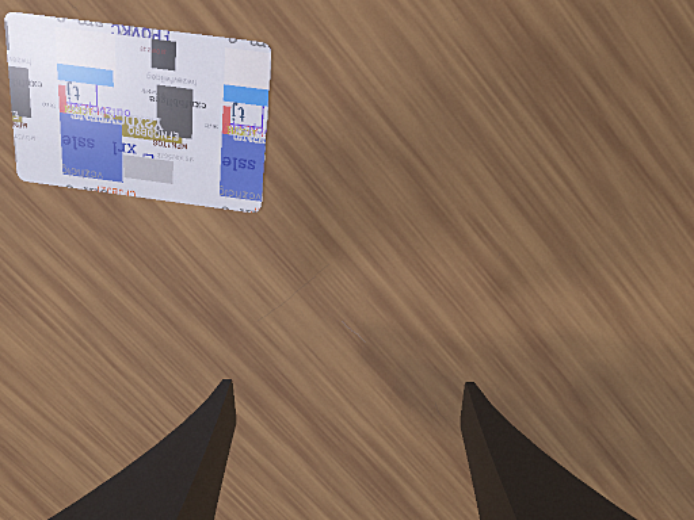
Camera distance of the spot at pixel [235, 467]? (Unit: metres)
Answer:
0.221 m.
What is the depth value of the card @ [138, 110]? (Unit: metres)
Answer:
0.178 m.
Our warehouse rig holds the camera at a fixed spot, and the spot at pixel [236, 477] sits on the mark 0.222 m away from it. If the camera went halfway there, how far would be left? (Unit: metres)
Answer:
0.111 m.
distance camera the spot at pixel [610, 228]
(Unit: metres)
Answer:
0.176 m.
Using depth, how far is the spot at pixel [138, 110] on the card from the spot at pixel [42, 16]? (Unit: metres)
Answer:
0.04 m.
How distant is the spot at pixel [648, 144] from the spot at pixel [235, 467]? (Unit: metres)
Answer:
0.189 m.
